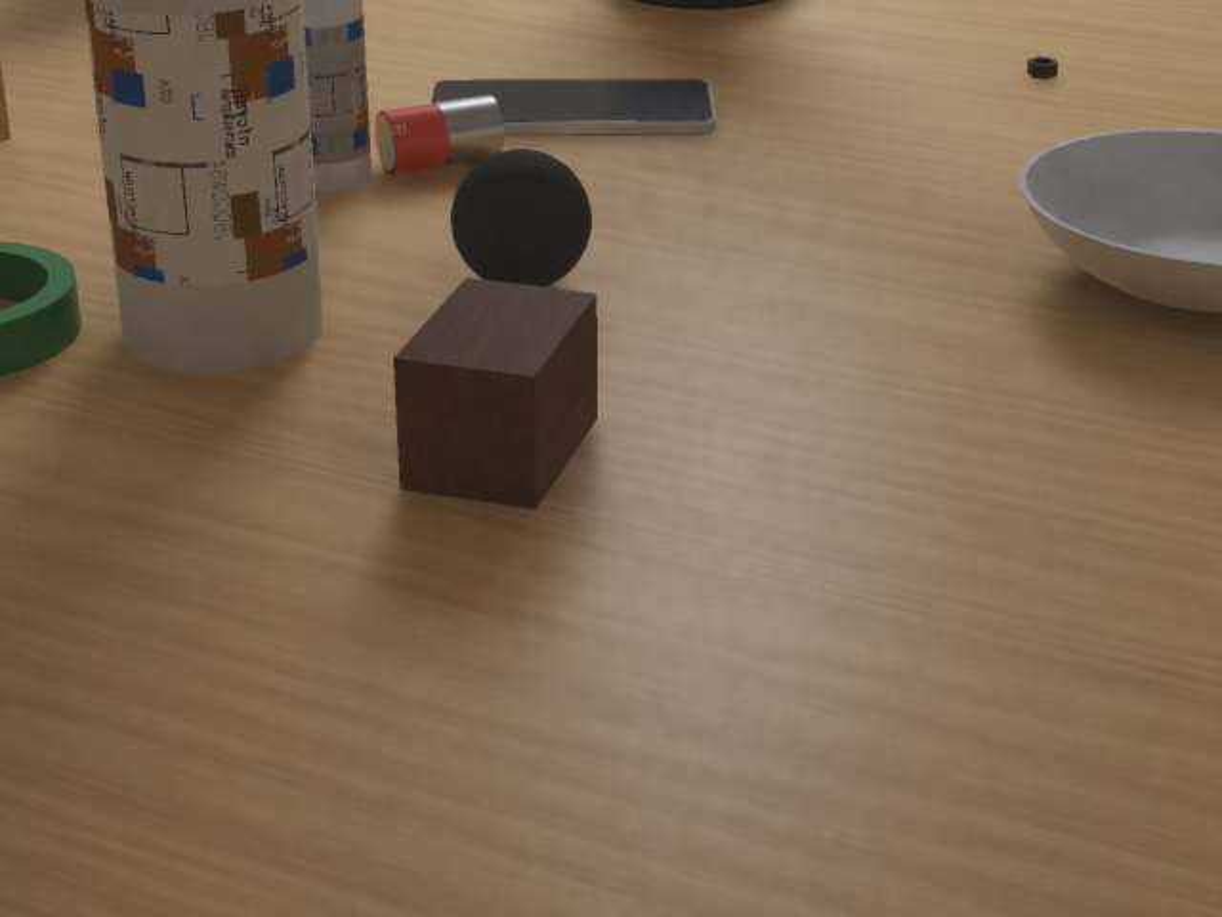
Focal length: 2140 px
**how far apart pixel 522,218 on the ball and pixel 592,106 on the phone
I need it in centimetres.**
26.8

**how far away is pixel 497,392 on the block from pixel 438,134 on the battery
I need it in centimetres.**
35.9

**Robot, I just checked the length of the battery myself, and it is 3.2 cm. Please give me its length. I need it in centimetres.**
3.2

